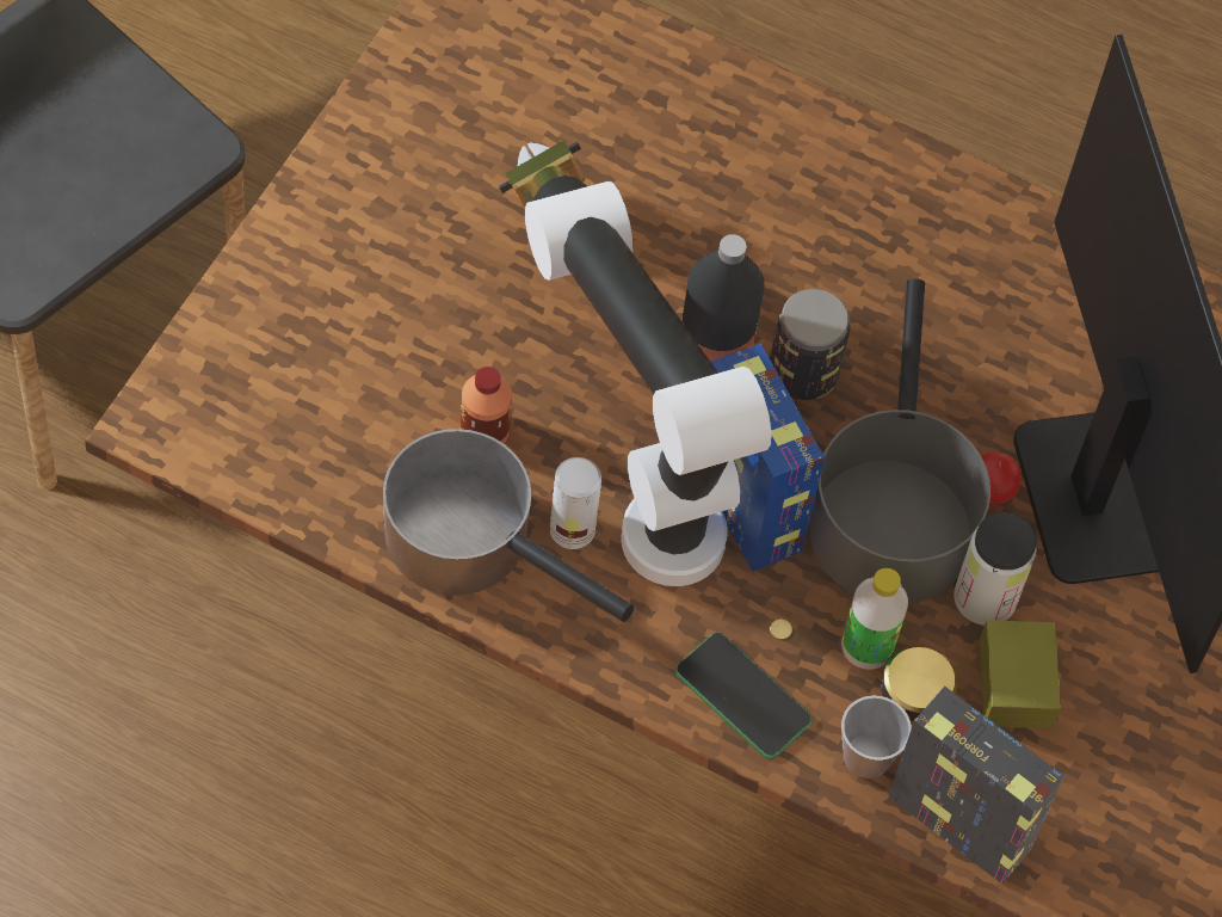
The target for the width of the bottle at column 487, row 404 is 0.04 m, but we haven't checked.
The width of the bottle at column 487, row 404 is 0.06 m.
